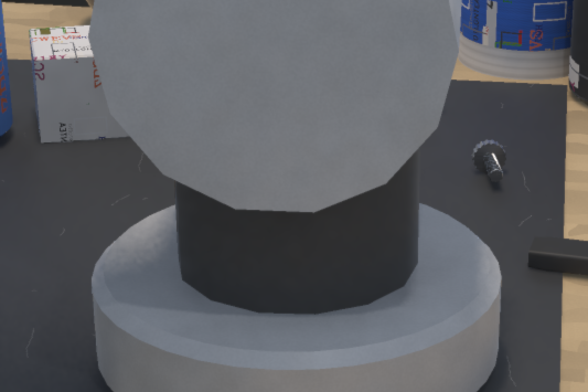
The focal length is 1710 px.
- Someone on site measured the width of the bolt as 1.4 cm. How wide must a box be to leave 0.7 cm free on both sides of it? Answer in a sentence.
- Going by the figure you gave, it's 2.8 cm.
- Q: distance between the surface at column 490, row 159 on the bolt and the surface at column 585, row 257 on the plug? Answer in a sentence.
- As the crow flies, the surface at column 490, row 159 on the bolt to the surface at column 585, row 257 on the plug is 9.8 cm.
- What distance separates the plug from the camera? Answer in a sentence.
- The z-distance from the camera to the plug is 65.1 cm.
